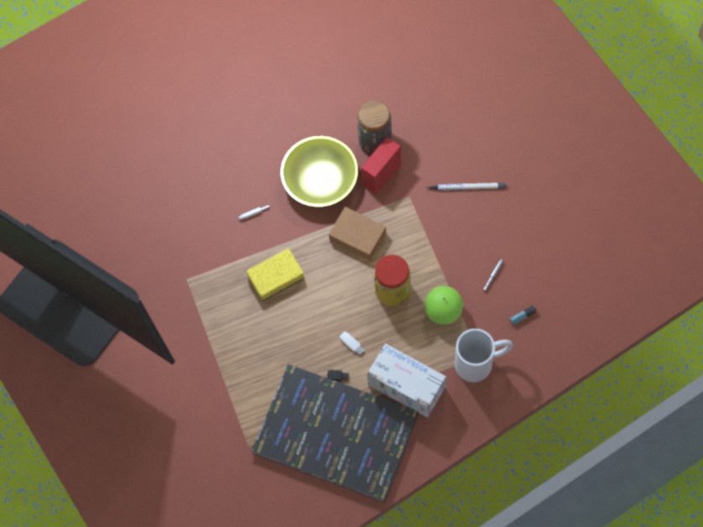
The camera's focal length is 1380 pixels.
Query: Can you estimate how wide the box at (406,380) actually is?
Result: 0.08 m
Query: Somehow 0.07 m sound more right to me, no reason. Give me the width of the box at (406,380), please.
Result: 0.08 m
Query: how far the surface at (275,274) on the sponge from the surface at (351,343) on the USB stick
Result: 0.19 m
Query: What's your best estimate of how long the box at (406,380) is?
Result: 0.13 m
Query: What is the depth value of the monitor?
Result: 2.51 m
